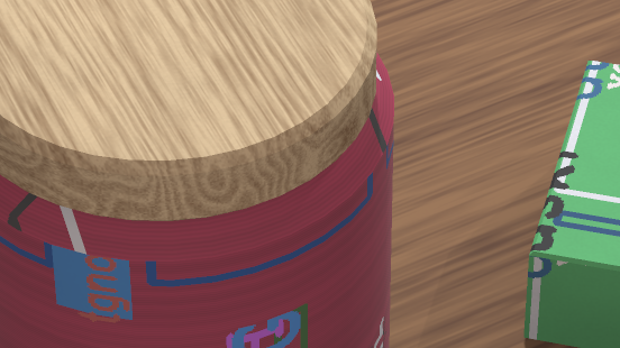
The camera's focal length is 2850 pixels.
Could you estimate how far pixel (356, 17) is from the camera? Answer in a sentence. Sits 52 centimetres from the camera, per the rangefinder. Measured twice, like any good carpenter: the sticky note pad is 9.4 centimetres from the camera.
It's 52 centimetres away.

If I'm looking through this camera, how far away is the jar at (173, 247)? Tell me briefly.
Depth: 50 centimetres.

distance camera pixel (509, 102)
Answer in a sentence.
That's 68.3 centimetres.

